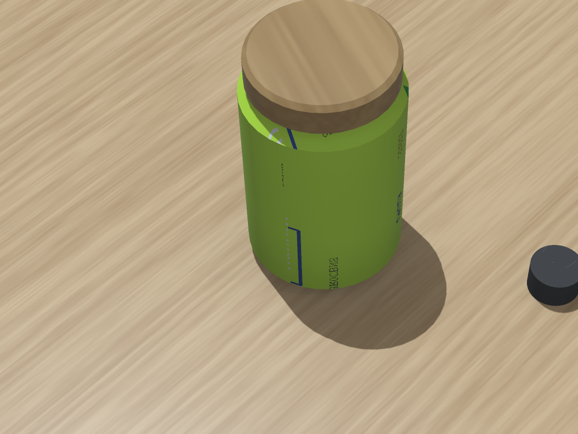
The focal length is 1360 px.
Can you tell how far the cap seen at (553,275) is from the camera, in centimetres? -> 55.8 centimeters
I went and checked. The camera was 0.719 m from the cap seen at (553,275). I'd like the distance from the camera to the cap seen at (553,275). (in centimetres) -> 71.9 centimeters
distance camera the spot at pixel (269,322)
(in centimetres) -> 72.6 centimeters
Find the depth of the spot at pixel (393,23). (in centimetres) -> 86.9 centimeters
